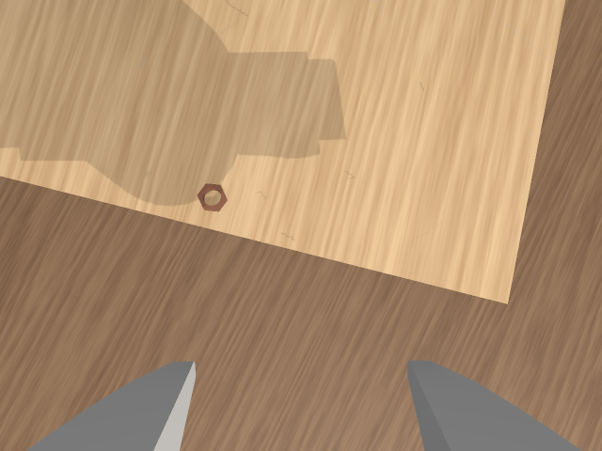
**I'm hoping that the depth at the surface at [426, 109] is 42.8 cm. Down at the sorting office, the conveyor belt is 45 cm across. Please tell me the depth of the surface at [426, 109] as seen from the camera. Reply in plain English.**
The distance from the camera to the surface at [426, 109] is 22.2 cm.

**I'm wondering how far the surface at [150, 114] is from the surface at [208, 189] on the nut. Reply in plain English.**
Straight-line distance, the surface at [208, 189] on the nut to the surface at [150, 114]: 3.9 cm.

